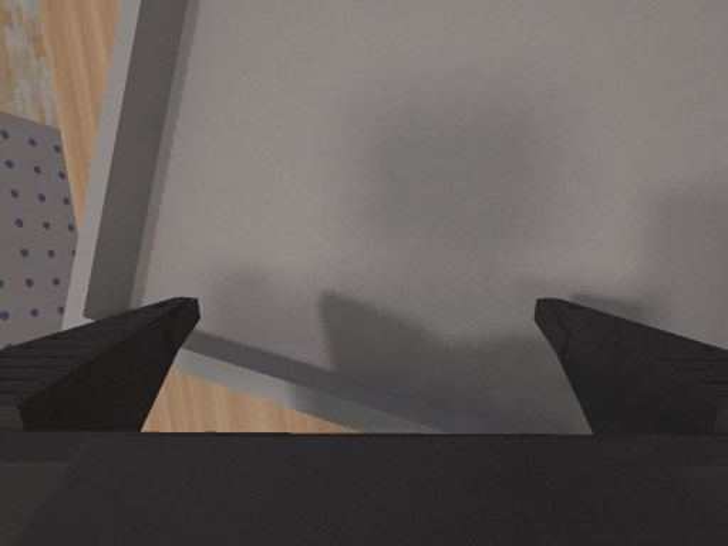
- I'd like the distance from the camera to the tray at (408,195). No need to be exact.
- approx. 15 cm
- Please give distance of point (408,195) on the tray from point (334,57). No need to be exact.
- approx. 5 cm
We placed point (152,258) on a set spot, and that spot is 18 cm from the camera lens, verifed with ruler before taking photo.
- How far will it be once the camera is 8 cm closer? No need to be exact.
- 10 cm
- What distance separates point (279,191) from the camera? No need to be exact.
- approx. 17 cm
